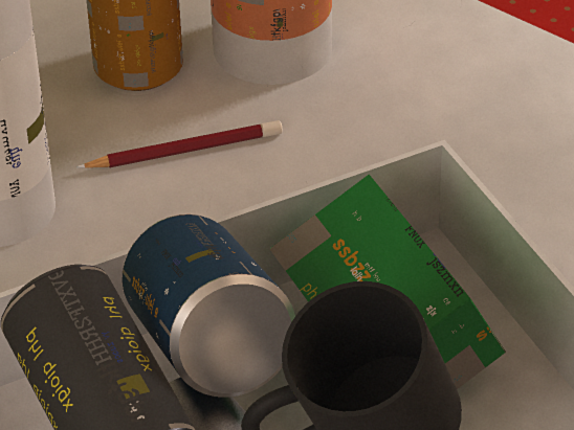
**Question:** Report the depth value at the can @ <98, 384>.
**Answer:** The depth is 1.065m.

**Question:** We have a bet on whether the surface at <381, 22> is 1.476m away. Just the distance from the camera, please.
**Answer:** That's 1.501m.

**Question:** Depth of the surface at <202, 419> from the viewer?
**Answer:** Maybe 1.121m.

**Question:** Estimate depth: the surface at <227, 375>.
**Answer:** It's 1.119m away.

